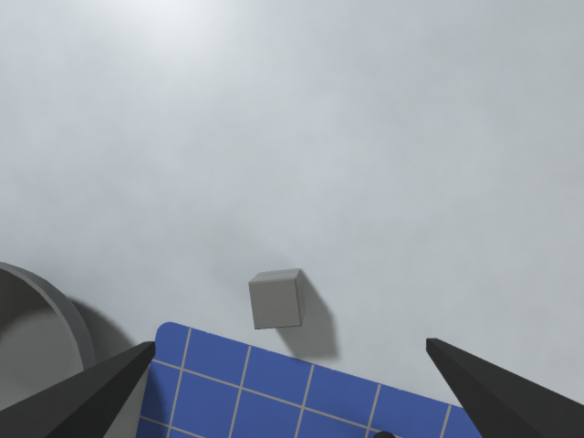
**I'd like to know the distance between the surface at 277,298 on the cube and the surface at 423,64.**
162 millimeters

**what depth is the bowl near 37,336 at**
218 millimeters

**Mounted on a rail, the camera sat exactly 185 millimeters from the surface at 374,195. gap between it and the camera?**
185 millimeters

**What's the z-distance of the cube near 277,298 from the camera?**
168 millimeters

